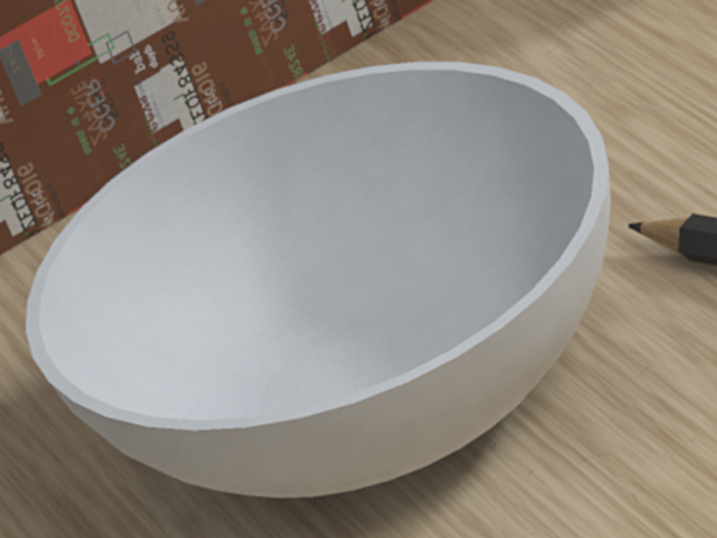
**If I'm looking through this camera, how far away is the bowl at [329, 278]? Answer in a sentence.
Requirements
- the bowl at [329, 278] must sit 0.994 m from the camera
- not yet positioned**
It's 0.732 m away.

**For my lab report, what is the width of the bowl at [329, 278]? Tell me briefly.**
0.121 m

